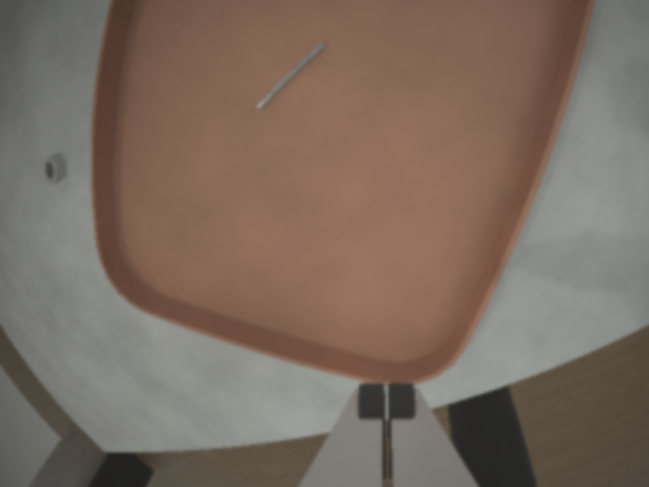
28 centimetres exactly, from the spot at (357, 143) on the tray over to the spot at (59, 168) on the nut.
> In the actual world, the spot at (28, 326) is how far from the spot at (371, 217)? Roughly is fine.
~57 centimetres
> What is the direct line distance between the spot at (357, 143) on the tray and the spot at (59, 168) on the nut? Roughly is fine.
28 centimetres
